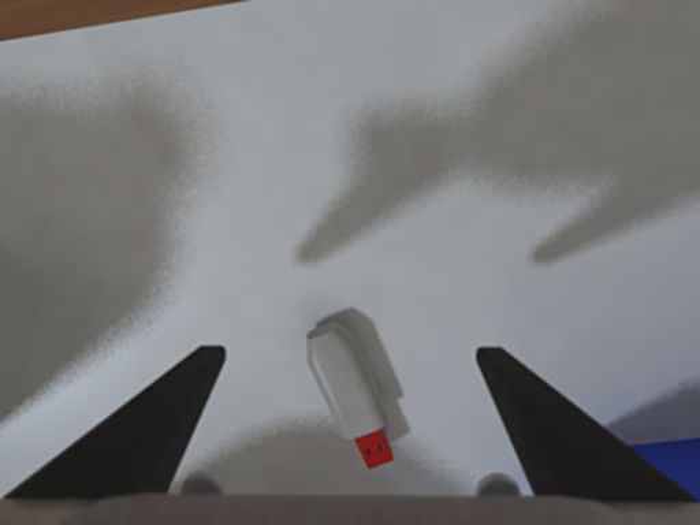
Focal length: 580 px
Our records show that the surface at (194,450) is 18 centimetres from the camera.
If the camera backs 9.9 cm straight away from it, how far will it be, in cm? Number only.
27.9
